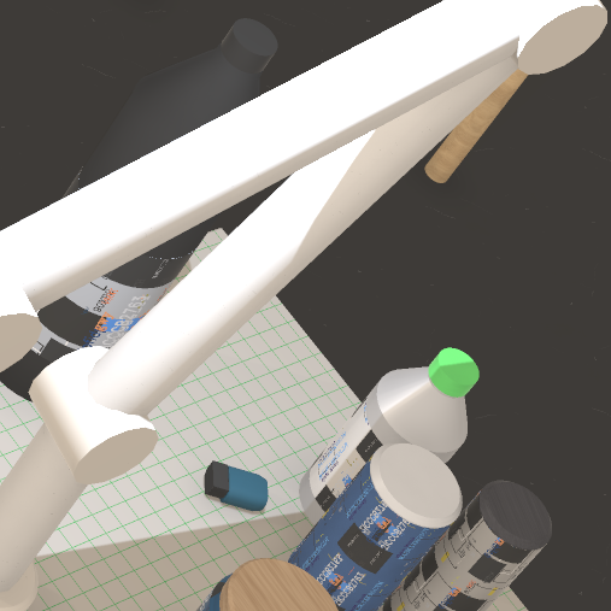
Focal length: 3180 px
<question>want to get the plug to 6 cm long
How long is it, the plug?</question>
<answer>Approximately 4 cm.</answer>
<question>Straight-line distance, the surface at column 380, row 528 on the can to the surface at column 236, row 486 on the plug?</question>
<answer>About 13 cm.</answer>
